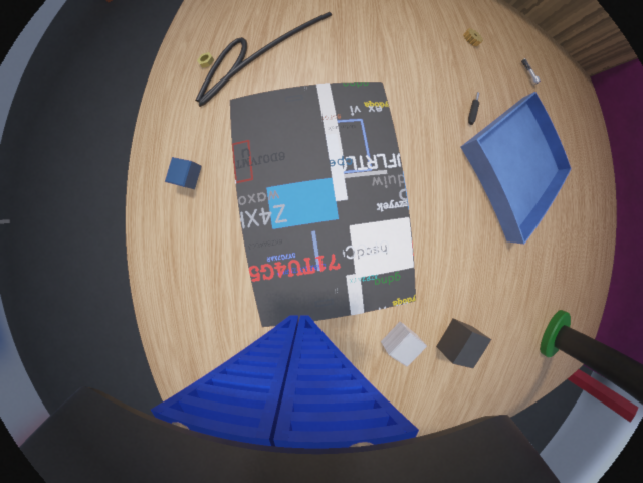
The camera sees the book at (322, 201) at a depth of 162 mm.
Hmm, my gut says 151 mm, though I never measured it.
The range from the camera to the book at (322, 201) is 162 mm.
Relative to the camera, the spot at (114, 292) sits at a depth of 785 mm.
